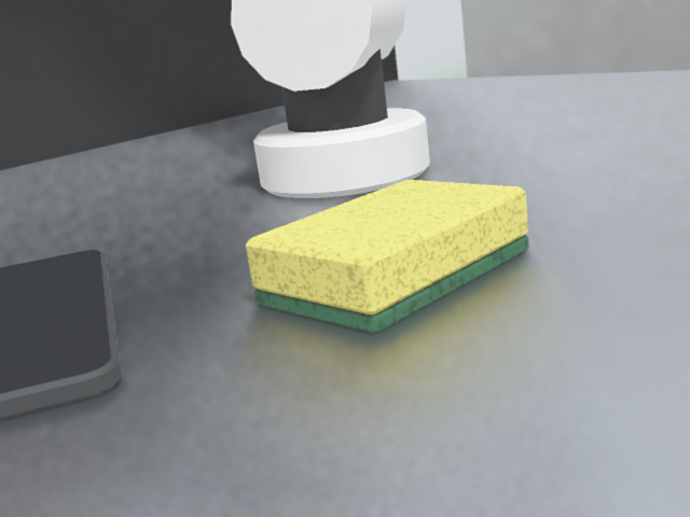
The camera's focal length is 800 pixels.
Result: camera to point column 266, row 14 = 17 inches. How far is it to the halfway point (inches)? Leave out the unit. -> 8.5
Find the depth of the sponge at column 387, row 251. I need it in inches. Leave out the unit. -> 10.1
